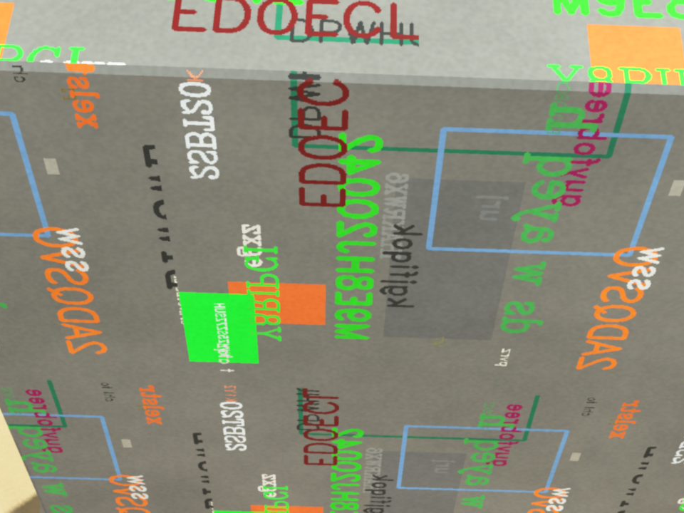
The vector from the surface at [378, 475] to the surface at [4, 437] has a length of 161 mm.
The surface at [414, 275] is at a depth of 182 mm.
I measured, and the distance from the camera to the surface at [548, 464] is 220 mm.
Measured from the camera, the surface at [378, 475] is 226 mm away.
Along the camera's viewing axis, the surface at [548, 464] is 220 mm out.
